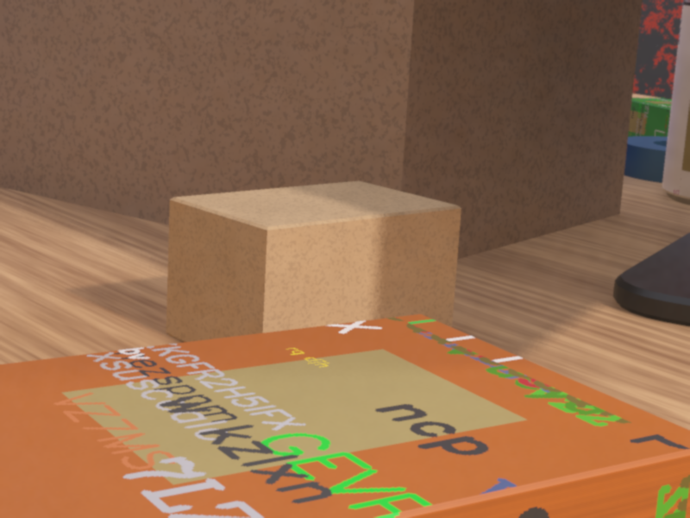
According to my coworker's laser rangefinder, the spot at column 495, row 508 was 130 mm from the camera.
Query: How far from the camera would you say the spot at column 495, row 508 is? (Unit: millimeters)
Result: 130 mm
